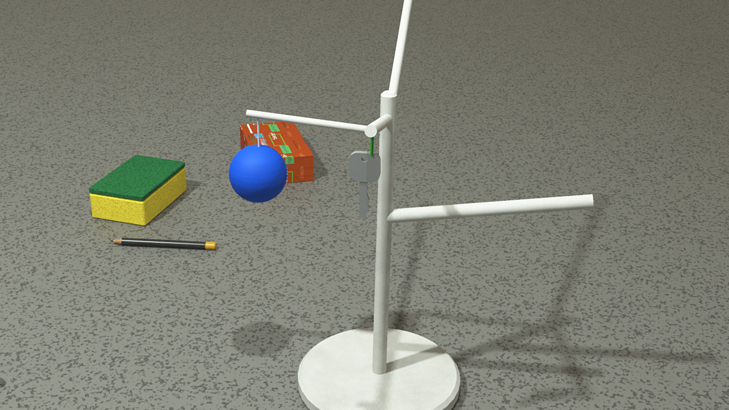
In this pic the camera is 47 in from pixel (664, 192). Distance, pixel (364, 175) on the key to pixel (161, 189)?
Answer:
about 21.2 in
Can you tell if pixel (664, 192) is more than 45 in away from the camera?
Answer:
yes
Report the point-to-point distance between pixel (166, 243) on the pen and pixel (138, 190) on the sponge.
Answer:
about 3.5 in
